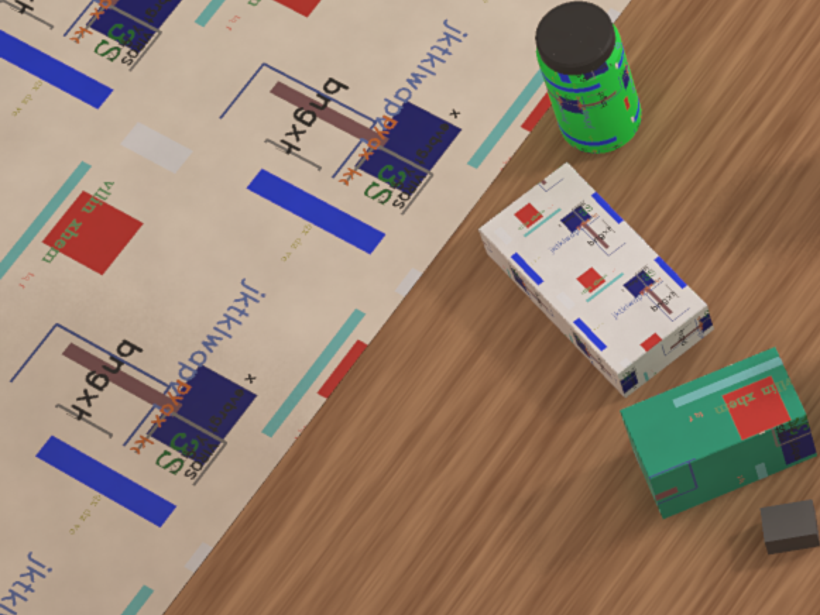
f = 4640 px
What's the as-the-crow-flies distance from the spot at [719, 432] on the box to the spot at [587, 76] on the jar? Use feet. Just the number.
1
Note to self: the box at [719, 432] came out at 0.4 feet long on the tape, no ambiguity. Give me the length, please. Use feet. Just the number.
0.4
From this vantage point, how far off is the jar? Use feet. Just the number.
11
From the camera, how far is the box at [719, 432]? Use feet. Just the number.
10.7
